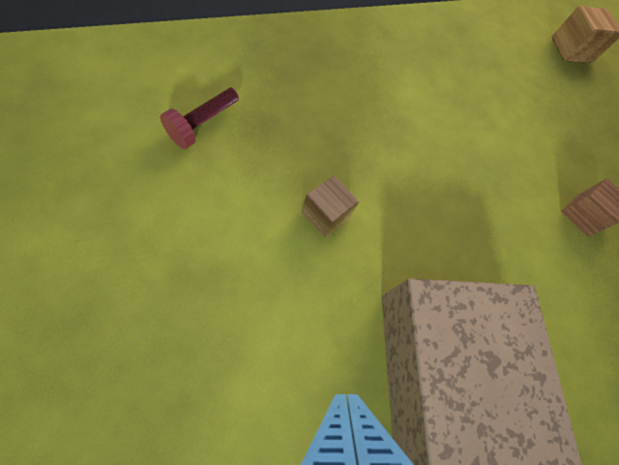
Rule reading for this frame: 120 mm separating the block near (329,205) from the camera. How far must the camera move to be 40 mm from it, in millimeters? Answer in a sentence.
That would be 80 mm.
